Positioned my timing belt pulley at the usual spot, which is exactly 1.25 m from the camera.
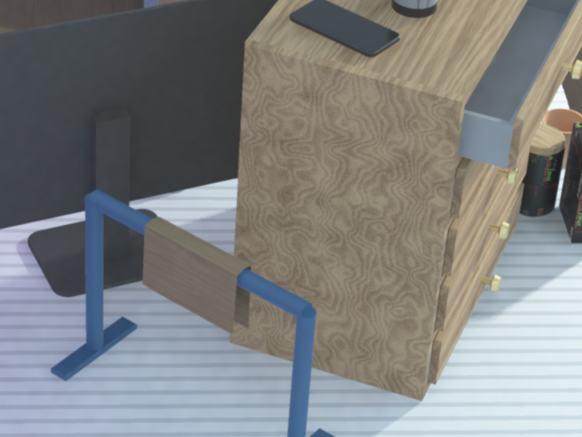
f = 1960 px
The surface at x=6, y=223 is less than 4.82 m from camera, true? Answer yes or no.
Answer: Yes
